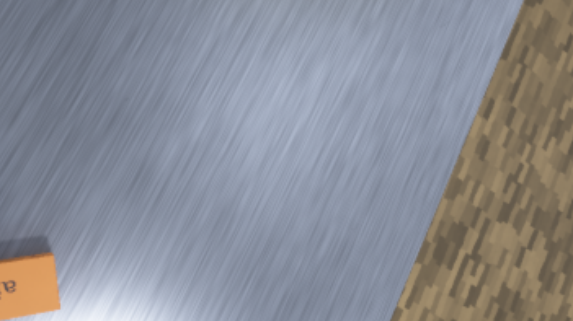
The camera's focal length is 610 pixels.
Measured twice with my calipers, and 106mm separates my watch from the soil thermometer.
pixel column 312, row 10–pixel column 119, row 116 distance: 187mm
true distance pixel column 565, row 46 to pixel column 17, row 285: 1607mm
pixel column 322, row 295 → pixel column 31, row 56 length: 289mm
